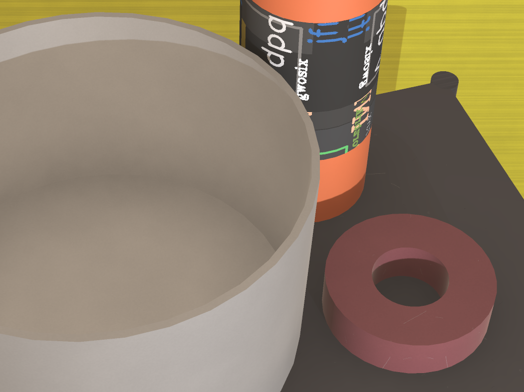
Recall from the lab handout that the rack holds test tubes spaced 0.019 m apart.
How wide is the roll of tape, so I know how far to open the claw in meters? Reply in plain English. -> The roll of tape measures 0.069 m across.
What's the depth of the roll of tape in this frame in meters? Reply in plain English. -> The range from the camera to the roll of tape is 0.488 m.
